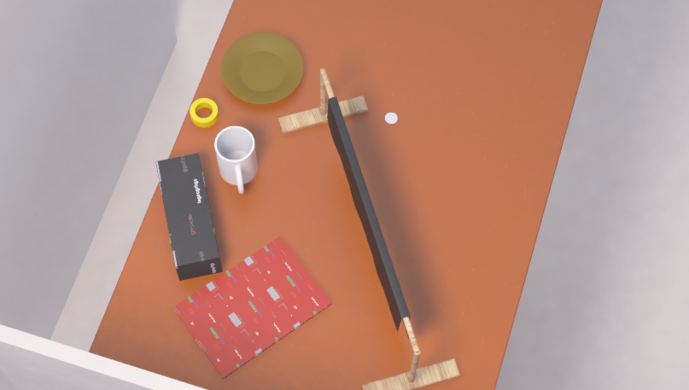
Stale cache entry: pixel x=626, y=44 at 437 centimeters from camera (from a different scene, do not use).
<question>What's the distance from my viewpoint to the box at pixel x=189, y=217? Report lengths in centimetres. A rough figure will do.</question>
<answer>219</answer>
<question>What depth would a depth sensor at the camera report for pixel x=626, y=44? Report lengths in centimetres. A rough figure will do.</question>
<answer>328</answer>
